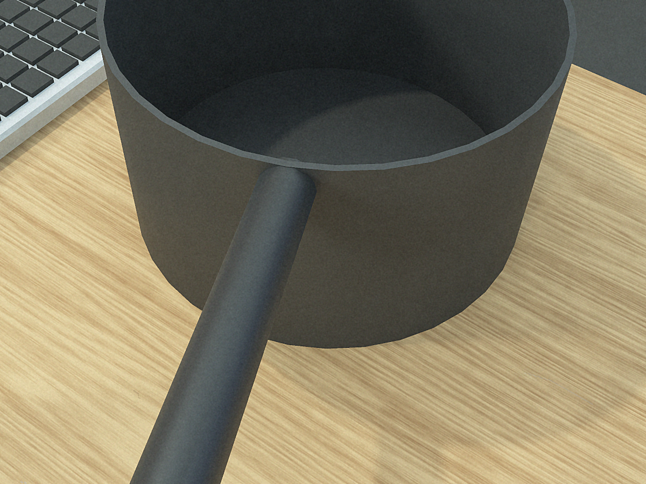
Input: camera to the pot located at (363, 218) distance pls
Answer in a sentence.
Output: The camera is 0.36 metres from the pot located at (363, 218).
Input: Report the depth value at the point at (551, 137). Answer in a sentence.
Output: I'd say 0.522 metres.
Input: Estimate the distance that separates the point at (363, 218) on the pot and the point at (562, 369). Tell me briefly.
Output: Close to 0.129 metres.
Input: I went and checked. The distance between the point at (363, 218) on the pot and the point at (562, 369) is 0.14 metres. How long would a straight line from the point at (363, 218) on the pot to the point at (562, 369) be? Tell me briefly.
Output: 0.14 metres
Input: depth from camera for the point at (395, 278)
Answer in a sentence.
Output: That's 0.428 metres.
